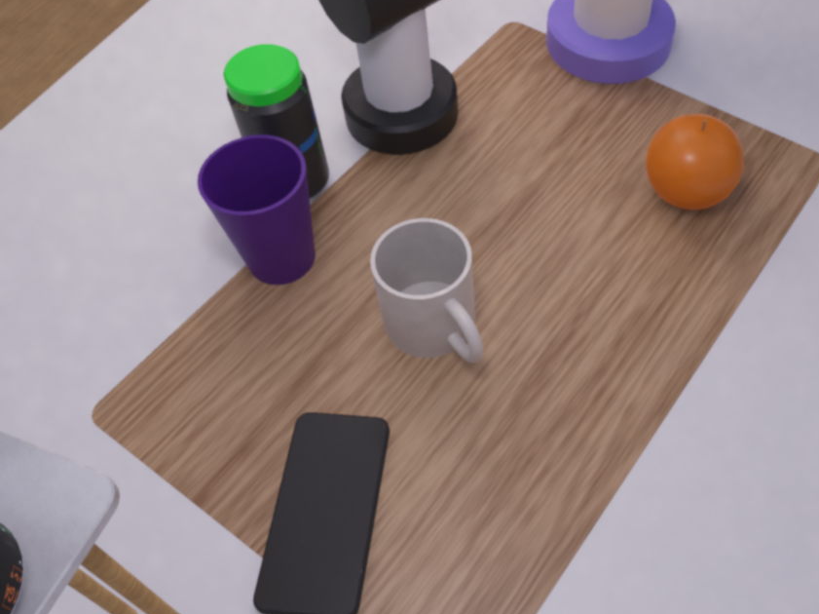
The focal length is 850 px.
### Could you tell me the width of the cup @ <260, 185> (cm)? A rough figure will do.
The cup @ <260, 185>: about 7 centimetres.

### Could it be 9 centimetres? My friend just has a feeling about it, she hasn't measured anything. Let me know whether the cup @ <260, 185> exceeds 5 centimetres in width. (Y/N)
Y

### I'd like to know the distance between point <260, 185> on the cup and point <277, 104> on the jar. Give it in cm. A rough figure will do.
Around 7 centimetres.

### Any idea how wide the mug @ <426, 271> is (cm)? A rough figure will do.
roughly 7 centimetres

